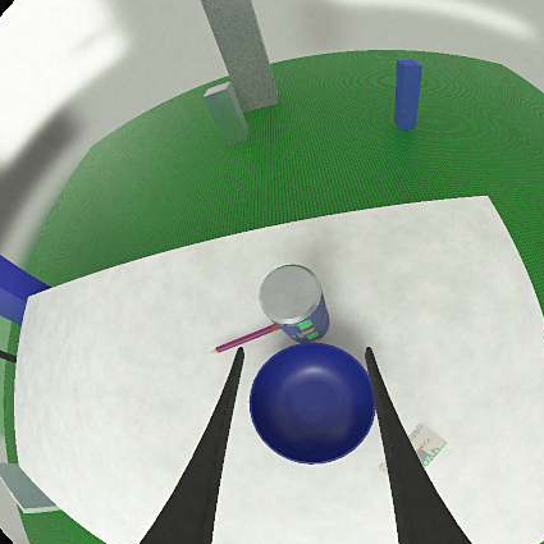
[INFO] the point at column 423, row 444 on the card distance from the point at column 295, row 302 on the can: 26 centimeters
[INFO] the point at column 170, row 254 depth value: 50 centimeters
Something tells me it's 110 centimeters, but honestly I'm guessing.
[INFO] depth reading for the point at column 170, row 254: 50 centimeters
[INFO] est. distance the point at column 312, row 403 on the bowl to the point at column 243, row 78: 268 centimeters
